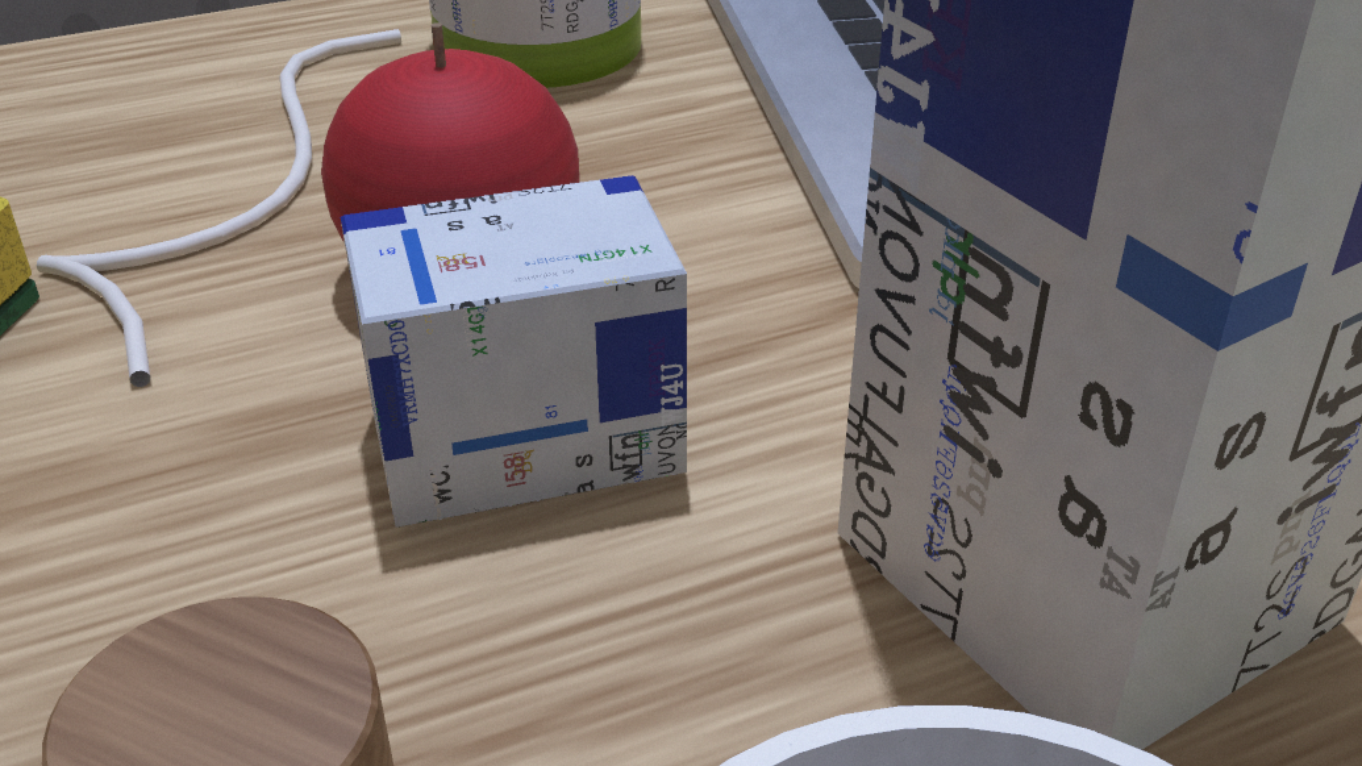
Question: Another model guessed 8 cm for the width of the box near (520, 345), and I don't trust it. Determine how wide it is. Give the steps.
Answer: Distance ≈ 28.6 cm
Edge pixels: (366, 371), (686, 318)
Size in pixels = sqrt((686 - 366)^2 + (371 - 318)^2) = 324 px
Focal length ≈ 1450 px
True size = distance * size in pixels / focal length = 28.6 * 324 / 1450 = 6.4 cm
